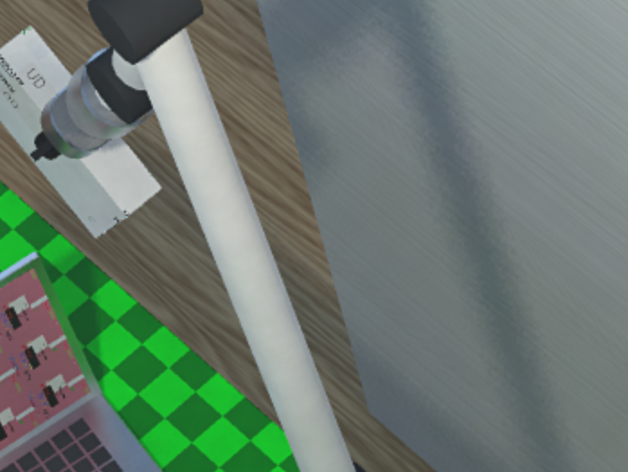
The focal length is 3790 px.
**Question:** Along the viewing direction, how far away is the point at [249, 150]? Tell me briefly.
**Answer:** Roughly 4.79 m.

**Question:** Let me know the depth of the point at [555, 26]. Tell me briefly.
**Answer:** Somewhere near 3.29 m.

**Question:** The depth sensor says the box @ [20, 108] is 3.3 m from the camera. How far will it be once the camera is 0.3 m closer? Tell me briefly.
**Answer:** That would be 3 m.

